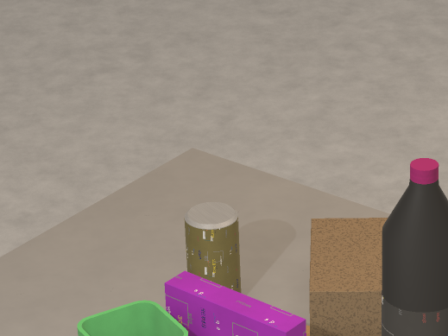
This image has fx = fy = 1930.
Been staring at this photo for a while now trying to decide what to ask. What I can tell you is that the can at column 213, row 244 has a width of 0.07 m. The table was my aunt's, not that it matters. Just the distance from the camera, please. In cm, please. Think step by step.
Physical size = 7.0 cm (given)
Edges: (186, 248), (238, 246)
Size in pixels = √((238 − 186)² + (248 − 246)²) = 52 px
Distance = focal length × physical size ÷ size in pixels = 1930 × 7.0 ÷ 52 = 259.8 cm
